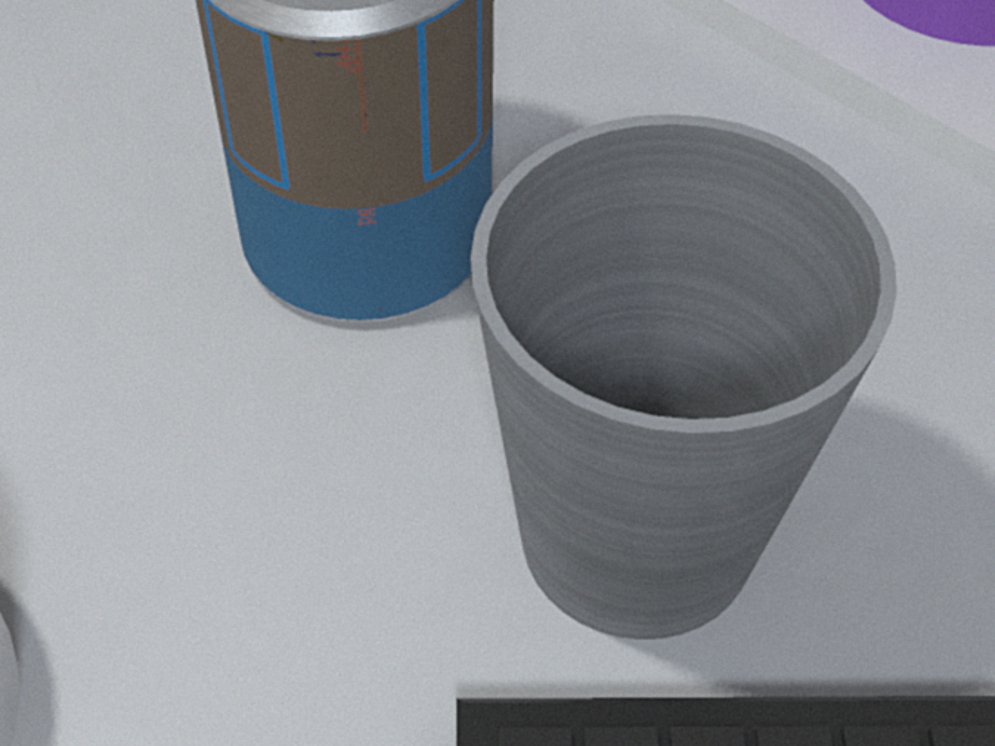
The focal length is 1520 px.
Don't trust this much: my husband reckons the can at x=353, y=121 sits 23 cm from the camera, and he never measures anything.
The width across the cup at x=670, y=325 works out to 8 cm.
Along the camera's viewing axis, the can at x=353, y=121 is 36 cm out.
